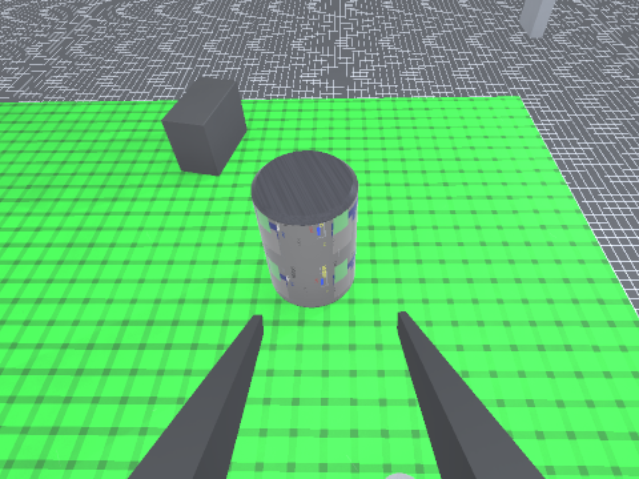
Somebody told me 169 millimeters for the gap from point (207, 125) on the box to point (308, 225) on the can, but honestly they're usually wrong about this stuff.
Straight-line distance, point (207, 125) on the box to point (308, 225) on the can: 211 millimeters.
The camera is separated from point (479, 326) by 315 millimeters.
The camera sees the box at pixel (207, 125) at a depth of 402 millimeters.
